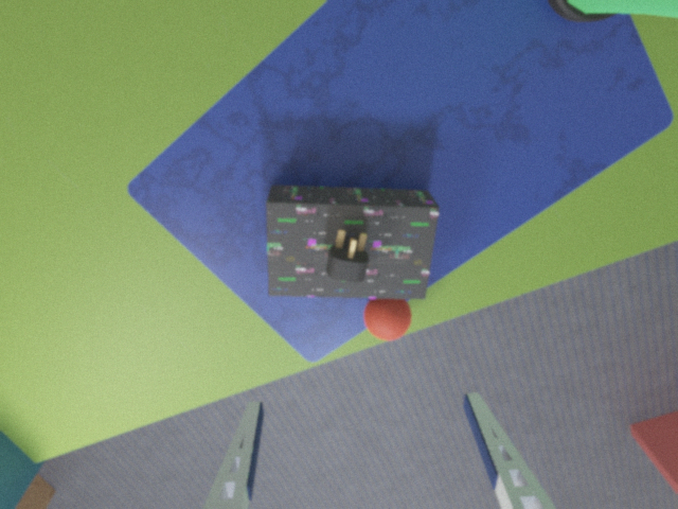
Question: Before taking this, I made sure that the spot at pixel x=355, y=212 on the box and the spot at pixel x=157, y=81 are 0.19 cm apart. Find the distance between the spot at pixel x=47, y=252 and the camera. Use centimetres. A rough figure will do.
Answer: It's about 51 cm away.

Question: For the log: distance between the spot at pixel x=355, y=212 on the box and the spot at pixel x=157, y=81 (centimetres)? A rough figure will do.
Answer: Roughly 23 cm. The 0.19 cm figure must have the wrong number or unit.

